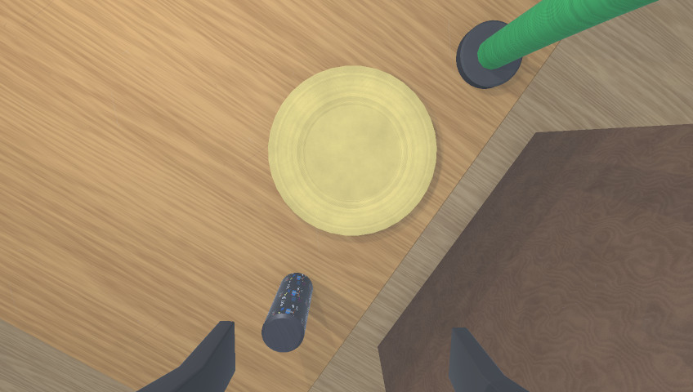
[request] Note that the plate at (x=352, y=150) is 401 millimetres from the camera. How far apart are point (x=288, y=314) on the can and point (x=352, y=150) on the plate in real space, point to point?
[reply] It comes to 202 millimetres.
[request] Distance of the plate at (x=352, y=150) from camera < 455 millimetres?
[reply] Yep.
